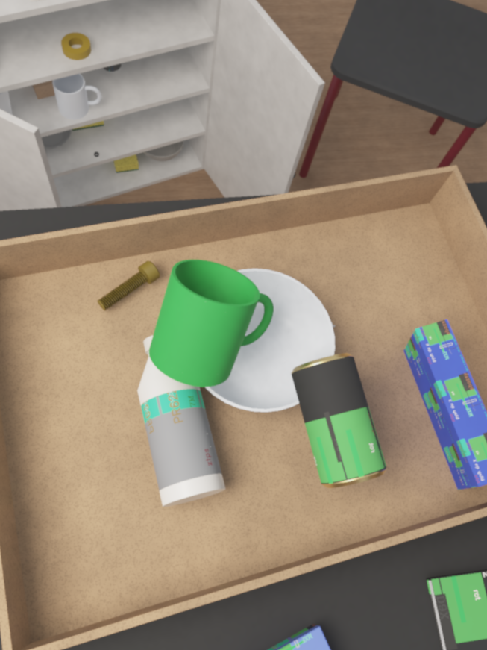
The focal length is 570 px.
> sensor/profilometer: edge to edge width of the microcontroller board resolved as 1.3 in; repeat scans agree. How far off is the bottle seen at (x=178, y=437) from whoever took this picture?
22.1 in
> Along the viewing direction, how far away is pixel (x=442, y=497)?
25.1 in
